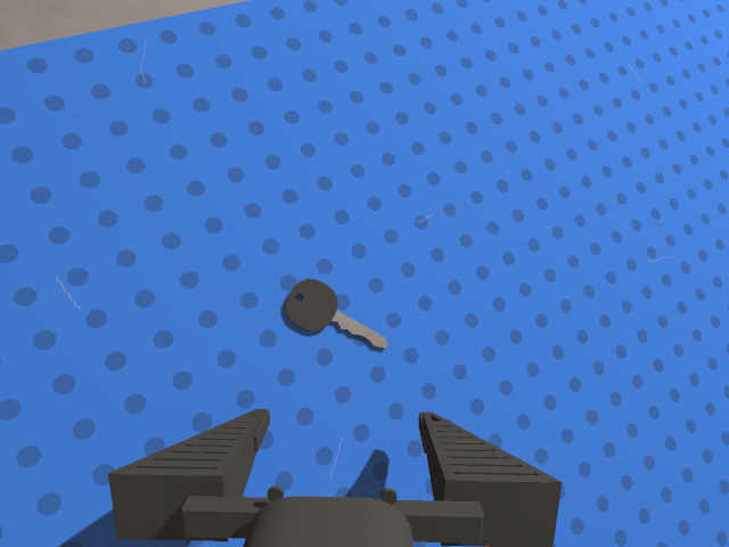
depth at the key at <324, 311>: 19.6 centimeters
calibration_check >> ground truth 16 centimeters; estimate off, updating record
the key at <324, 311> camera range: 16 centimeters
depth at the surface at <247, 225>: 16.1 centimeters
